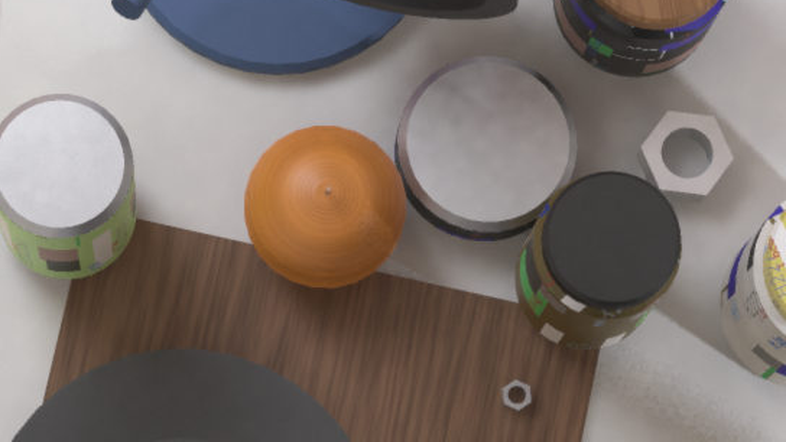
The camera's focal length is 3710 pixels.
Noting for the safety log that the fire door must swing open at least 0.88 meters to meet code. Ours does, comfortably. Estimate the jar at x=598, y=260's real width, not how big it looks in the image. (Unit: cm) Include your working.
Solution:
Depth ≈ 165.7 cm
Endpoints: (539, 216), (655, 303)
Span in pixels = √((655 - 539)² + (303 - 216)²) = 145 px
Actual span = depth × span in pixels / focal length = 165.7 × 145 / 3710 = 6.5 cm
